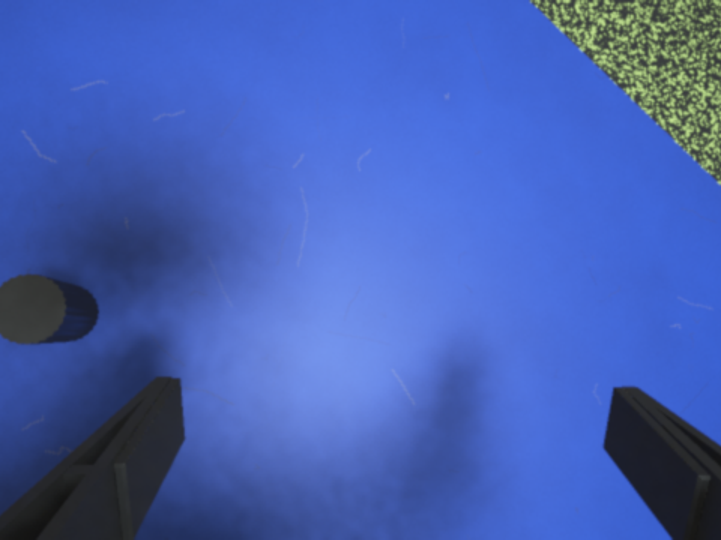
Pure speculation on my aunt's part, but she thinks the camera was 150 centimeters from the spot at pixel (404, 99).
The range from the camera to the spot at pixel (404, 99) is 18.5 centimeters.
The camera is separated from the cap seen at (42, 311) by 12.6 centimeters.
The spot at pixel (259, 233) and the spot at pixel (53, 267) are 6.1 centimeters apart.
